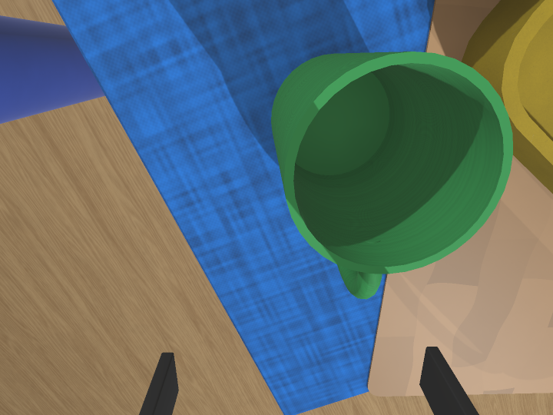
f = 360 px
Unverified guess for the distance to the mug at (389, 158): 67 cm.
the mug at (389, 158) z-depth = 20.1 cm
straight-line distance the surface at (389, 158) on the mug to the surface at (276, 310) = 13.9 cm
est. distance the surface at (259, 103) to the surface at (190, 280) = 106.9 cm
